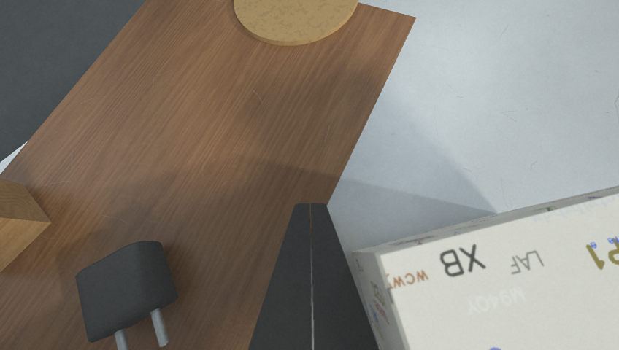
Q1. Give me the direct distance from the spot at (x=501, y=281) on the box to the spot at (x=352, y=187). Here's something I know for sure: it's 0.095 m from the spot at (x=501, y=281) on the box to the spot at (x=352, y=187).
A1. 0.095 m

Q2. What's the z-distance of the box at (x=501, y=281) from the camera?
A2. 0.048 m

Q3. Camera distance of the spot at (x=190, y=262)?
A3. 0.137 m

